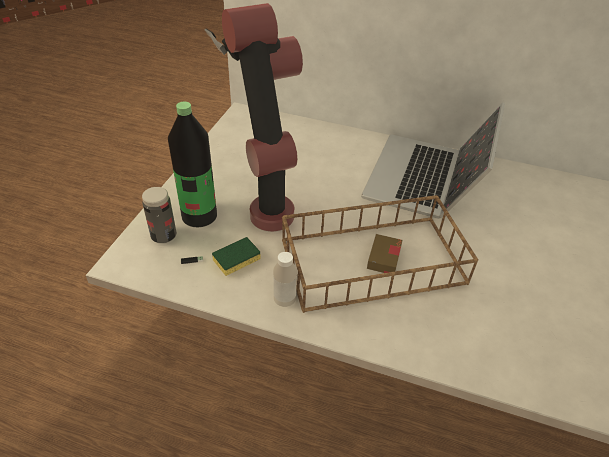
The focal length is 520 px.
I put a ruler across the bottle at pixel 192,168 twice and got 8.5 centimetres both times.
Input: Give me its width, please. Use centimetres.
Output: 8.5 centimetres
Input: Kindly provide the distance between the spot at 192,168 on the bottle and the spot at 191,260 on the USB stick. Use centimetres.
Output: 20.7 centimetres
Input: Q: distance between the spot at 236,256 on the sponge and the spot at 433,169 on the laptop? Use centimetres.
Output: 62.7 centimetres
